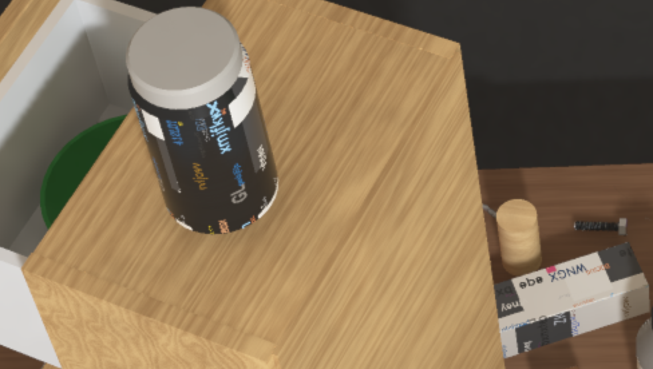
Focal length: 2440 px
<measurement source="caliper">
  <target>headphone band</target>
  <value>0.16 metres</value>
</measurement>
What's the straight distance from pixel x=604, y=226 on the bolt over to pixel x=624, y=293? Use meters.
~0.09 metres
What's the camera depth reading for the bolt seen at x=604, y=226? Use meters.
Estimated at 1.85 metres.
